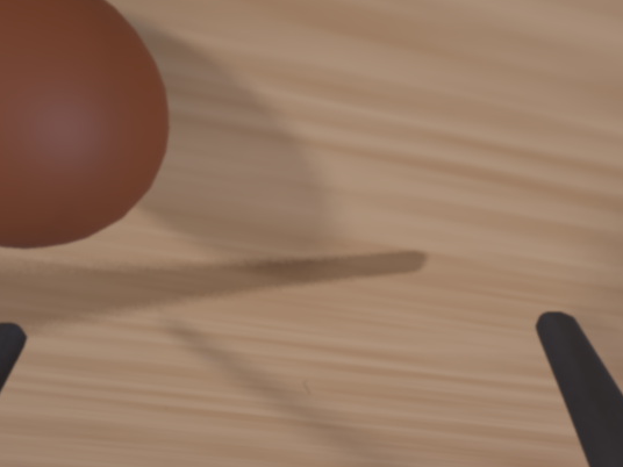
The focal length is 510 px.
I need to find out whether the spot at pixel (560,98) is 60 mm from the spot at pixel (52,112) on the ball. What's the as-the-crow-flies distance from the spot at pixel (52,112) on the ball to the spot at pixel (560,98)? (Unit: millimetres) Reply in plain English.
~83 mm
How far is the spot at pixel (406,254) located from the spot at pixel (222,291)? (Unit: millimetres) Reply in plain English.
I'd say 49 mm.
